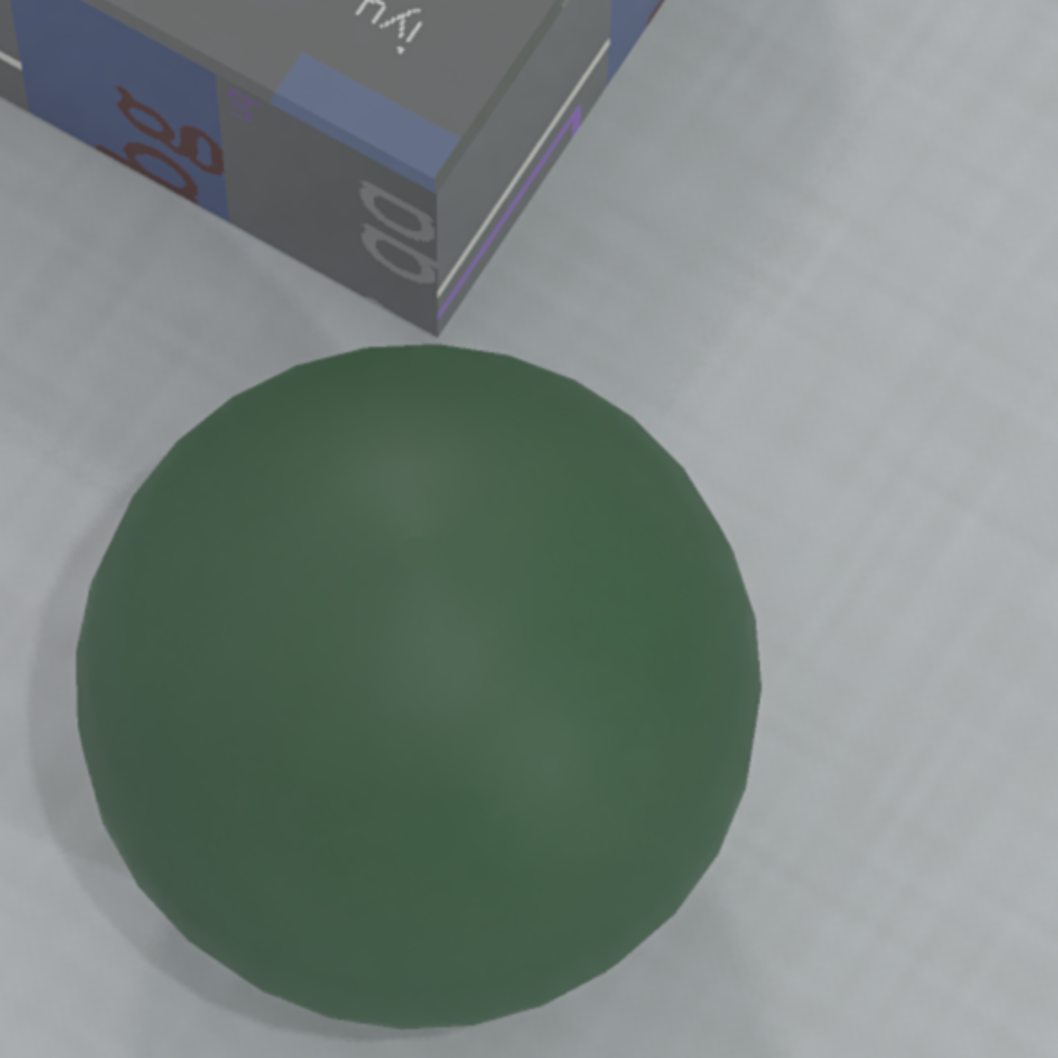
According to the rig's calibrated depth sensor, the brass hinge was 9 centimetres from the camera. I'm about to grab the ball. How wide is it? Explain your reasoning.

Depth ≈ 39.4 cm
Endpoints: (80, 633), (753, 738)
Span in pixels = sqrt((753 - 80)^2 + (738 - 633)^2) = 681 px
Focal length ≈ 4880 px
True span = depth * span in pixels / focal length = 39.4 * 681 / 4880 = 5.5 cm
